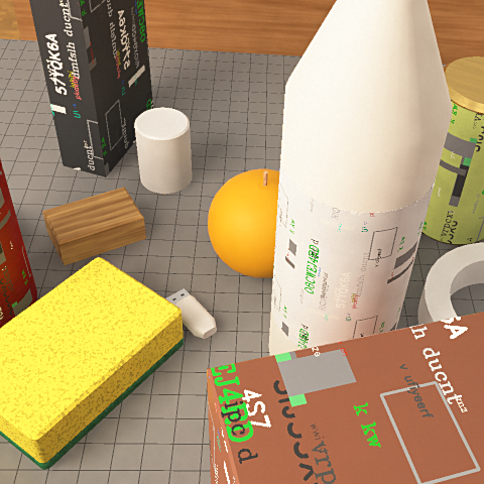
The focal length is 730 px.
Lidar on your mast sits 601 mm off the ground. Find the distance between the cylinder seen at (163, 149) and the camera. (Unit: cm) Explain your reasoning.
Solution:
Physical size ≈ 6.2 cm
Opposite edges: (161, 108), (165, 192)
Size in pixels = √((165 − 161)² + (192 − 108)²) = 84 px
Distance = focal length × physical size / size in pixels = 730 × 6.2 / 84 = 53.9 cm
